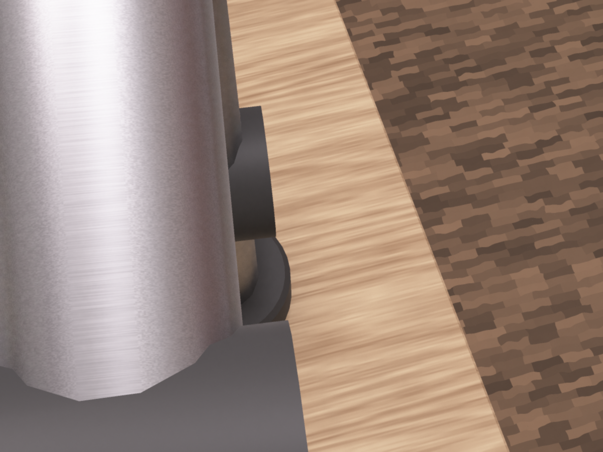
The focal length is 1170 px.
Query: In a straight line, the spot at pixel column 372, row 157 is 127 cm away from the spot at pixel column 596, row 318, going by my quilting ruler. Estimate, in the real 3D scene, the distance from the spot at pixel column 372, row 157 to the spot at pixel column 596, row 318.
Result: 127 cm.
